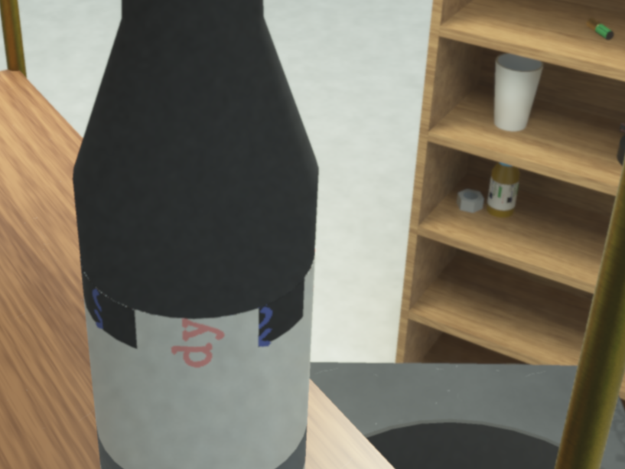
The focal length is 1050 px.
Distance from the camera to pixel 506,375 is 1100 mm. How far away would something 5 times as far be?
5500 mm
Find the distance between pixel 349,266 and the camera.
3029 mm
